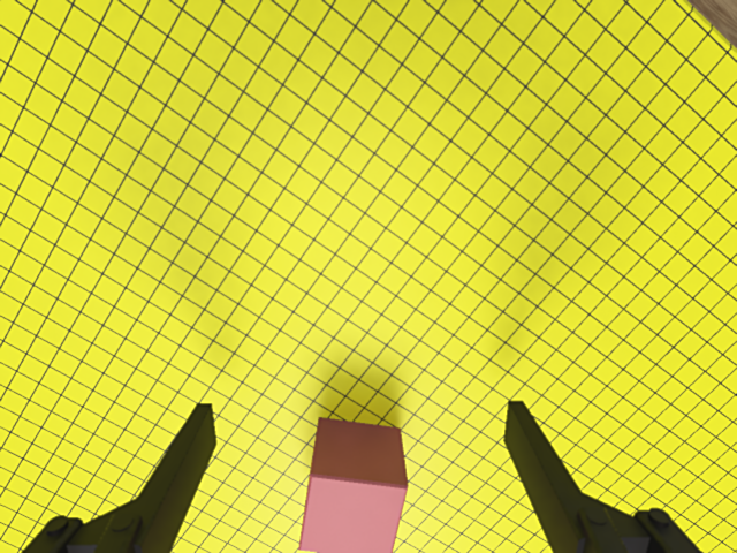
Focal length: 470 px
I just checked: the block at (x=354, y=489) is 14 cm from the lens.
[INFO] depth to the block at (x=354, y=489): 14 cm
